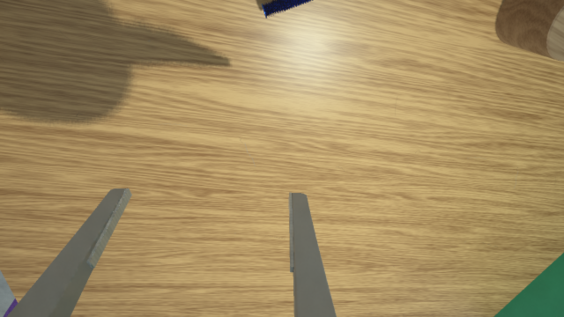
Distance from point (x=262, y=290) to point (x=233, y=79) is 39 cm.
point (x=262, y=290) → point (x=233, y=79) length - 39 cm
